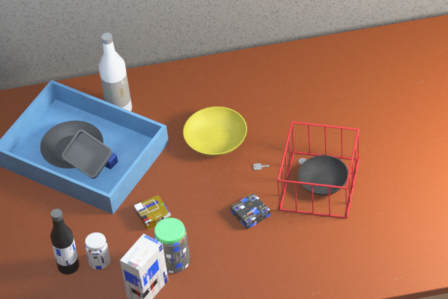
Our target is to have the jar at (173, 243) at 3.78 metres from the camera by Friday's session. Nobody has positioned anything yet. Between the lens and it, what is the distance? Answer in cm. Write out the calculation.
Actual size ≈ 6.9 cm
Edge pixels: (163, 248), (187, 239)
Size in pixels = √((187 − 163)² + (248 − 239)²) = 26 px
Focal length ≈ 1690 px
Depth = focal length × actual size ÷ size in pixels = 1690 × 6.9 ÷ 26 = 448.5 cm
